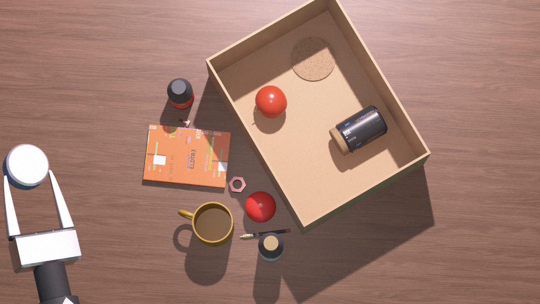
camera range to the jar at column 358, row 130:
3.41 meters
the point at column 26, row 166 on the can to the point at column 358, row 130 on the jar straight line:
0.73 meters
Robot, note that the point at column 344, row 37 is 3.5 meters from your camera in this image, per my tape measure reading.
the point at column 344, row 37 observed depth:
3.5 meters
